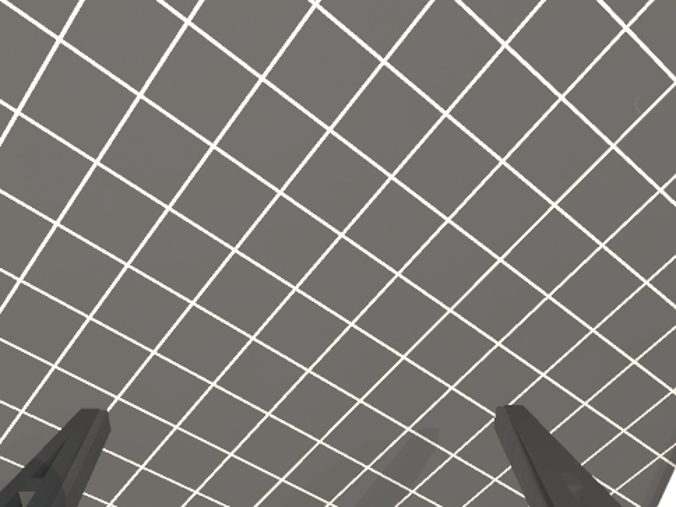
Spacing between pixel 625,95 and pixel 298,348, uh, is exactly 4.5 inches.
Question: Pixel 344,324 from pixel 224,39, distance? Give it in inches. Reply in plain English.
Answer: Straight line: 3.5 inches.

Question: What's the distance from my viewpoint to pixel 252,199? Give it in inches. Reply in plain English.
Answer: That's 6 inches.

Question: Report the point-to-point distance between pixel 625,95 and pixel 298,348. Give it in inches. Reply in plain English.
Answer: Straight line: 4.5 inches.

